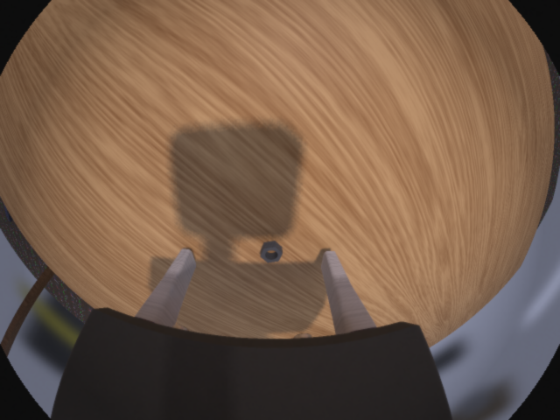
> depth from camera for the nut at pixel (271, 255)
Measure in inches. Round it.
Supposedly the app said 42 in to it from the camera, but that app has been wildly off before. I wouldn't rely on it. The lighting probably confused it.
Roughly 4 in
